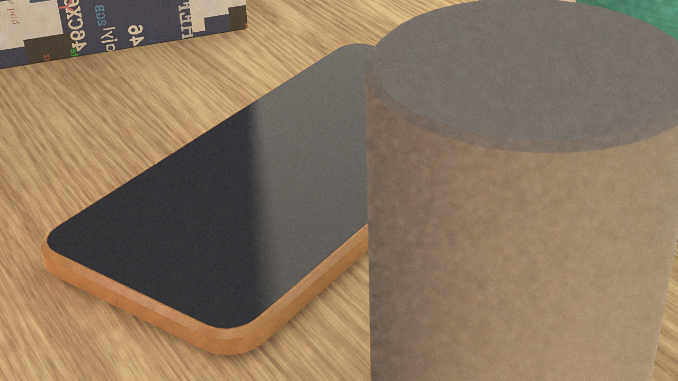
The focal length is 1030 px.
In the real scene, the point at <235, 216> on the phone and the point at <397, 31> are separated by 104 mm, point to point.
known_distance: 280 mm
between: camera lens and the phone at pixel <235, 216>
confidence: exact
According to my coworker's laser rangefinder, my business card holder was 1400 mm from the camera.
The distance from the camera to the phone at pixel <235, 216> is 280 mm.
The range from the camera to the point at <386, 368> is 203 mm.
